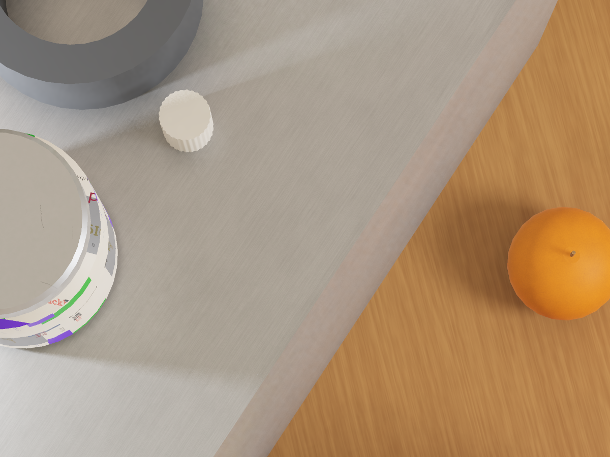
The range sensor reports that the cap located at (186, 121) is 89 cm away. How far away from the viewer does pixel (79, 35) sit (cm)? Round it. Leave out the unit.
93

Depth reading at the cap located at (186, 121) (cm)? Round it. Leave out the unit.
89

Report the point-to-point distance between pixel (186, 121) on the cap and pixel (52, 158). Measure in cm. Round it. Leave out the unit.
10

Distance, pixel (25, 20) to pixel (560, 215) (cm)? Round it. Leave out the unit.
49

